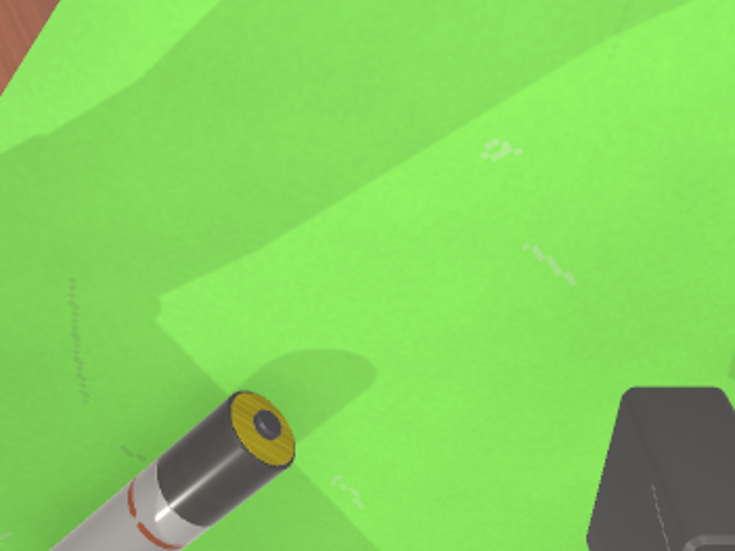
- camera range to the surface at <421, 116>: 9cm
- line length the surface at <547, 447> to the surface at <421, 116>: 5cm
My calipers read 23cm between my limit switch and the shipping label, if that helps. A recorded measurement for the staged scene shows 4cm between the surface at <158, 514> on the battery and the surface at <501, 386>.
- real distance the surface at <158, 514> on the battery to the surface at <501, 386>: 4cm
